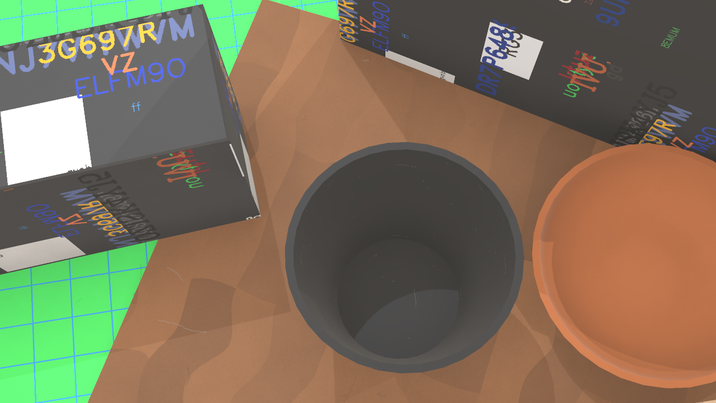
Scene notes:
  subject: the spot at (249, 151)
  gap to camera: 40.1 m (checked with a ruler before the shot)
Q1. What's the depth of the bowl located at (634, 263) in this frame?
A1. 37.6 cm.

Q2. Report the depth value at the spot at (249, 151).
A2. Roughly 40.1 cm. The 40.1 m figure must have the wrong number or unit.

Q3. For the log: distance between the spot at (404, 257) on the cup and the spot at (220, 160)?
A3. 10.2 cm.

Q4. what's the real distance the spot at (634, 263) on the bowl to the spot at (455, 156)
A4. 11.6 cm.

